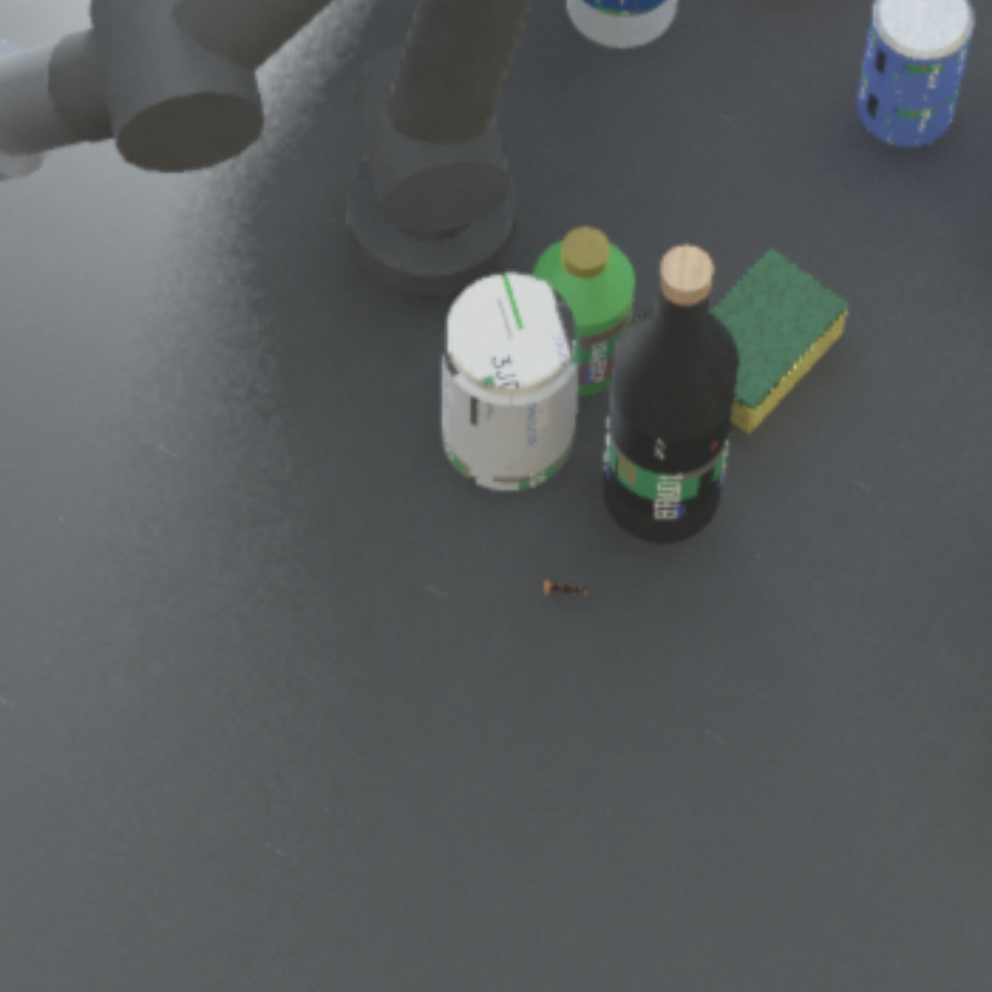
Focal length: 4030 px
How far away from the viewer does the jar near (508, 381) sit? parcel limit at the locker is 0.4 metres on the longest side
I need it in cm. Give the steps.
Physical size ≈ 8.3 cm
Opposite edges: (443, 382), (576, 382)
Apparent size = 576 − 443 = 133 px
Distance = focal length × physical size / apparent size = 4030 × 8.3 / 133 = 251.5 cm
